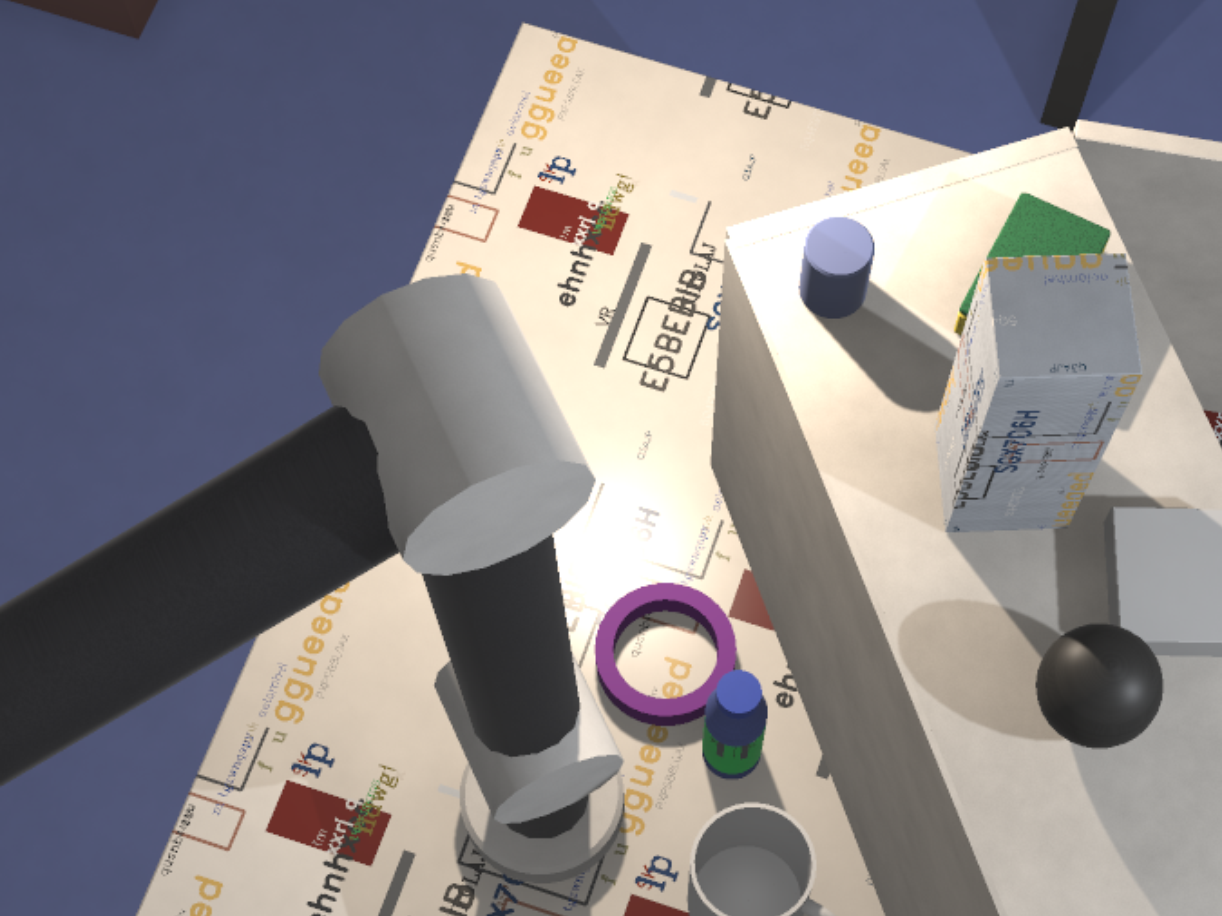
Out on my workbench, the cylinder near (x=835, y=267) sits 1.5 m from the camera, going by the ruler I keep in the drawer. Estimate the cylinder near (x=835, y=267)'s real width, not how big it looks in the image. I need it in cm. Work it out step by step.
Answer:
Distance ≈ 150.0 cm (from the question)
Edge pixels: (803, 263), (870, 272)
Size in the image = √((870 − 803)² + (272 − 263)²) = 68 px
Focal length ≈ 2030 px
Actual size = distance × size in the image ÷ focal length = 150.0 × 68 ÷ 2030 = 5.0 cm
